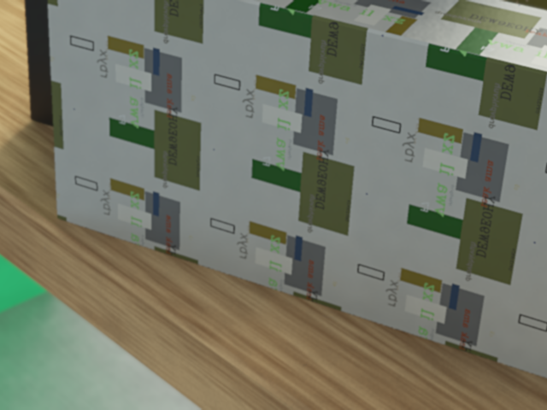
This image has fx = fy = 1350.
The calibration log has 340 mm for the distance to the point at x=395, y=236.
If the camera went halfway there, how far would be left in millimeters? 170 mm
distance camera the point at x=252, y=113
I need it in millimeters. 342 mm
